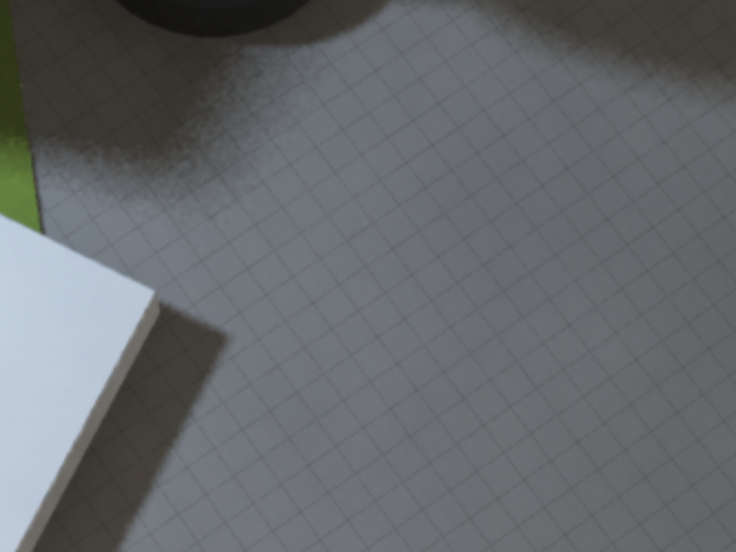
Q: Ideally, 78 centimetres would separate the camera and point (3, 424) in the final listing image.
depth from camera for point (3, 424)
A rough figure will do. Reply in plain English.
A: It's about 66 centimetres away.
